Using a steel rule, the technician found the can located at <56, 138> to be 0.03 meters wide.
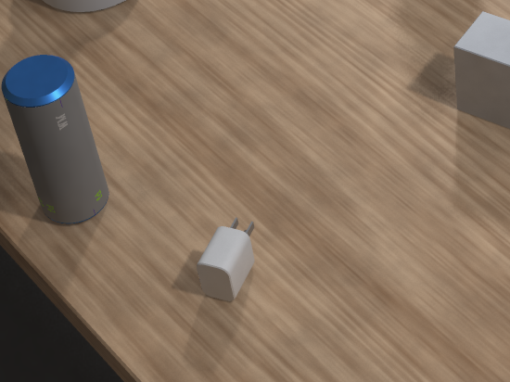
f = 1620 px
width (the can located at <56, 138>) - 0.03 meters.
